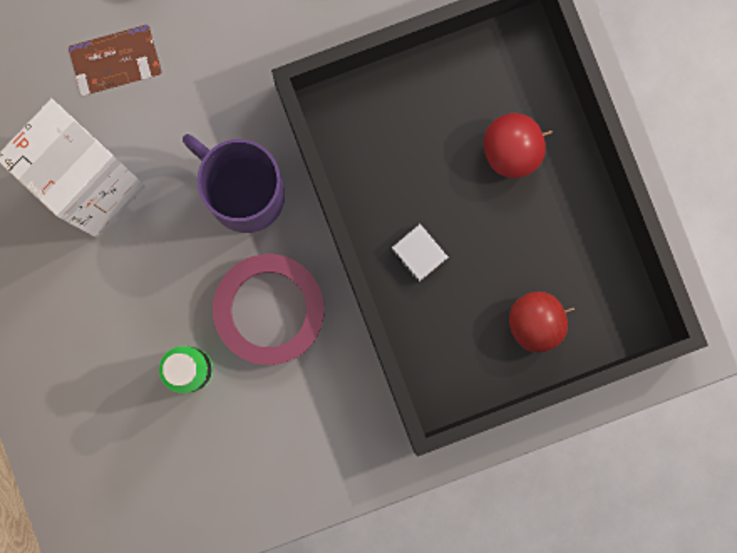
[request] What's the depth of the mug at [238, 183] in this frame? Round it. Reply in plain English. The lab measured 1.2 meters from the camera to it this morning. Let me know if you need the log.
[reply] The camera depth at the mug at [238, 183] is 1.2 meters.
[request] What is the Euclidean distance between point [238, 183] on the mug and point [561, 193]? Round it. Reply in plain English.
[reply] From point [238, 183] on the mug to point [561, 193] it is 0.3 meters.
